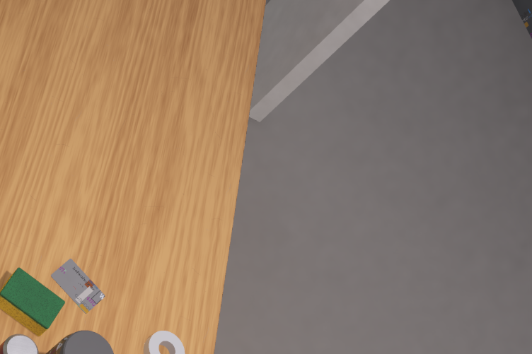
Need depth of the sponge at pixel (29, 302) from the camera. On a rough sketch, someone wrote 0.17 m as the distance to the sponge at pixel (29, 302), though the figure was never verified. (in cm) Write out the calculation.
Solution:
True size ≈ 9.2 cm
Opposite edges: (5, 284), (53, 319)
Size in the image = √((53 − 5)² + (319 − 284)²) = 59 px
Focal length ≈ 1010 px
Distance from the camera = focal length × true size ÷ size in the image = 1010 × 9.2 ÷ 59 = 157.5 cm
